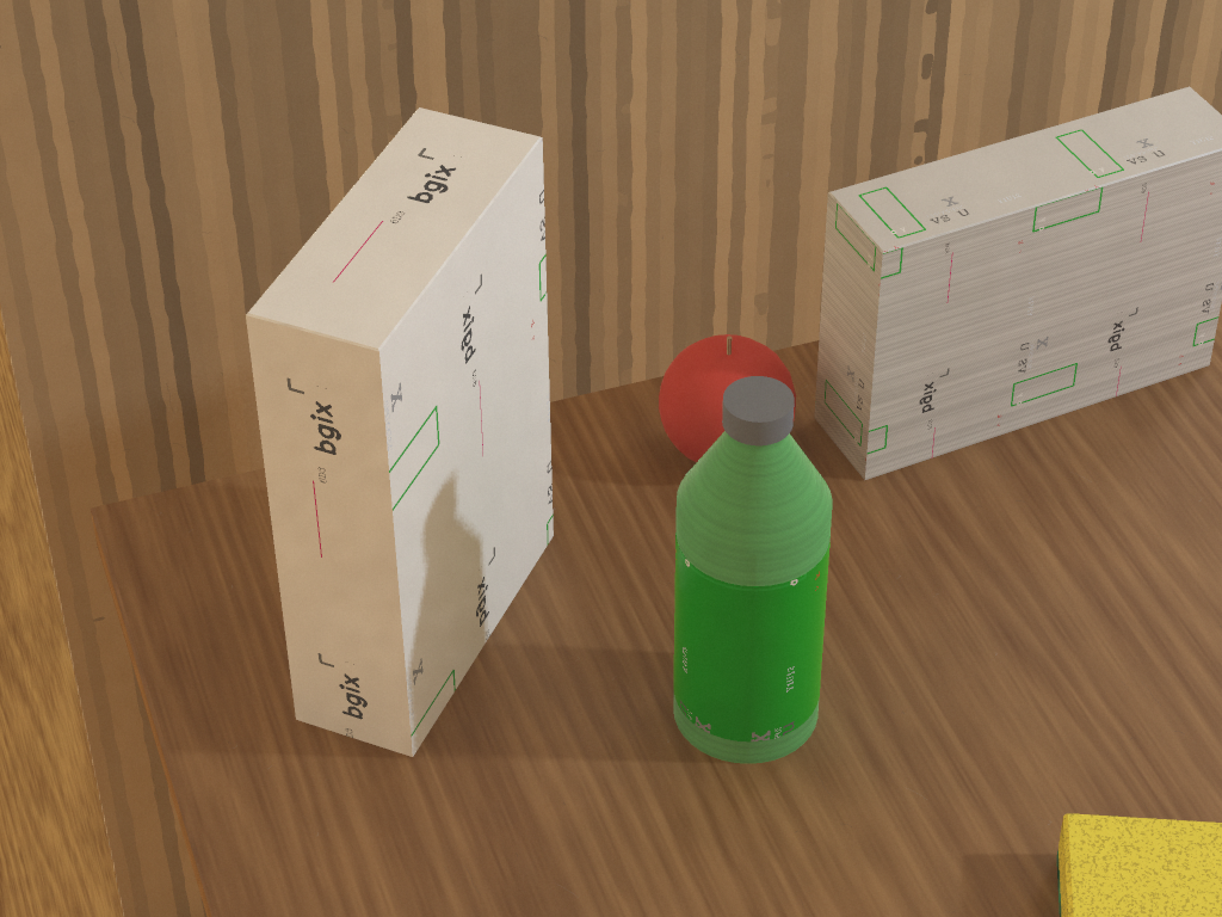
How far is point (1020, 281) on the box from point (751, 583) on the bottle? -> It's about 268 millimetres.
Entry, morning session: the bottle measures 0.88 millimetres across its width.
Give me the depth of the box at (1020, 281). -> 1320 millimetres.
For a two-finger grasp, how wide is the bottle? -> It looks closer to 66 millimetres, so I'd double-check that 0.88 millimetres.
